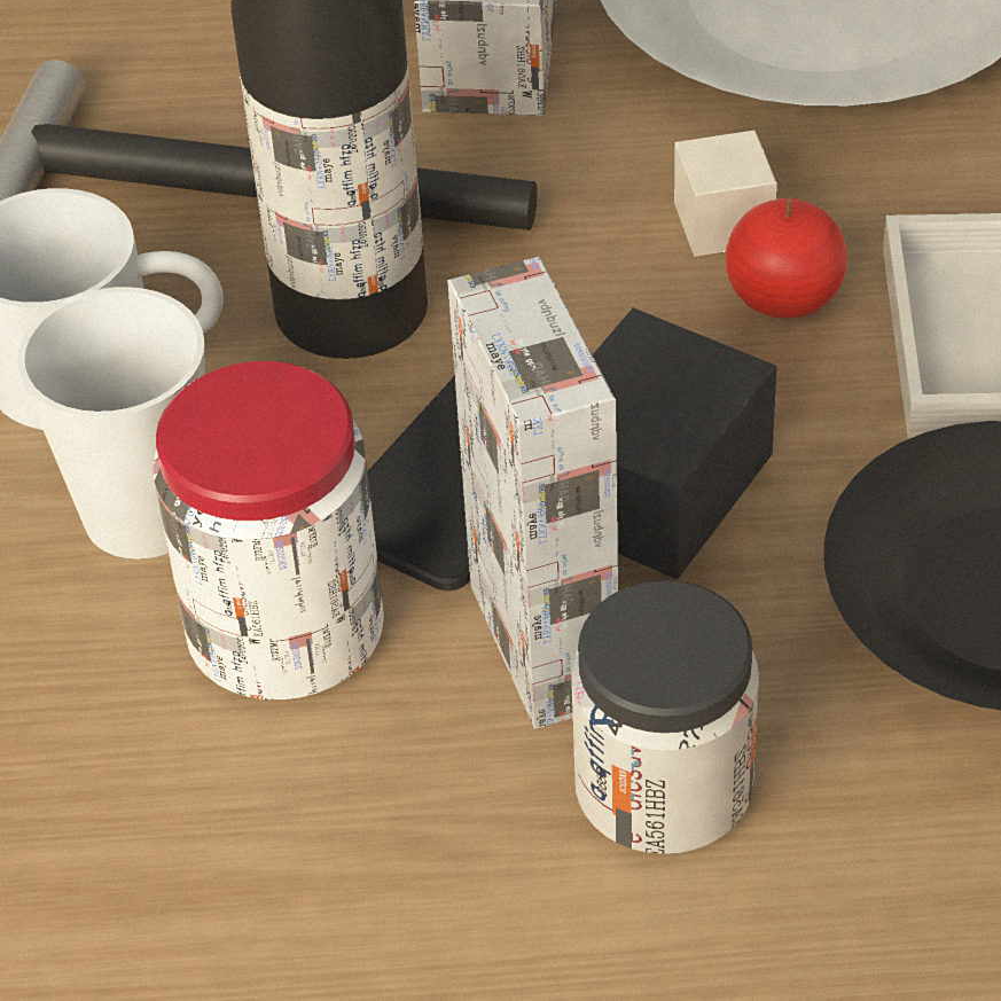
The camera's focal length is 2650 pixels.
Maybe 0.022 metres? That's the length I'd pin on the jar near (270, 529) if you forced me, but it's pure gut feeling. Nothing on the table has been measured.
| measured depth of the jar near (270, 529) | 1.063 metres |
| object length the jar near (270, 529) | 0.148 metres |
